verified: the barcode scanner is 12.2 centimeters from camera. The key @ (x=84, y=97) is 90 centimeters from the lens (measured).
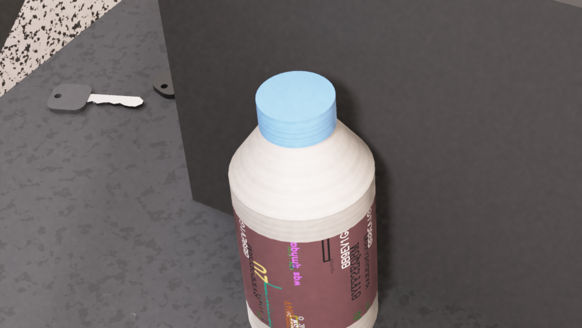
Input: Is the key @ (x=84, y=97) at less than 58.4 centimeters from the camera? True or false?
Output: False.
